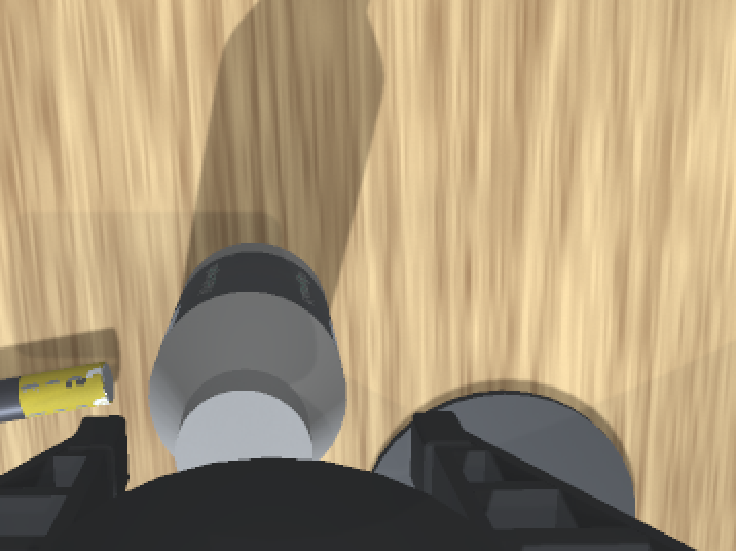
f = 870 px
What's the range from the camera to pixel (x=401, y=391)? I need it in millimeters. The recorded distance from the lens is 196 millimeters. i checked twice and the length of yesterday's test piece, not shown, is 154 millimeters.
196

